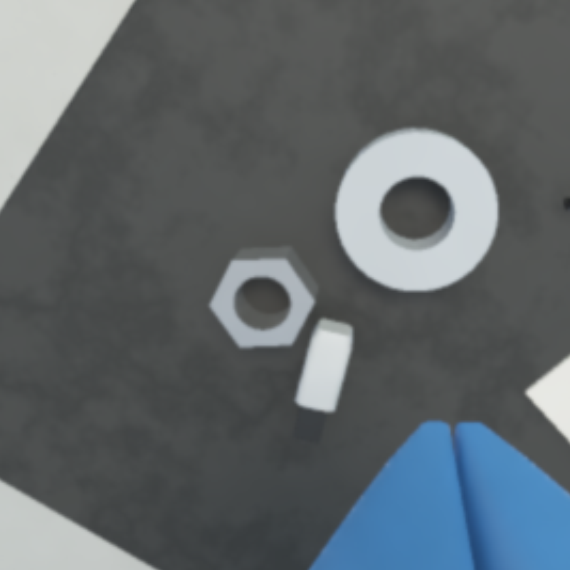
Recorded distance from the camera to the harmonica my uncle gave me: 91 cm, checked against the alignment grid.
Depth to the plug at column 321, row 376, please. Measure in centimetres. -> I'd say 31.5 cm.
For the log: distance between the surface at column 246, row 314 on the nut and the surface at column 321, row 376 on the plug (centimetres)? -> About 4.3 cm, straight-line.
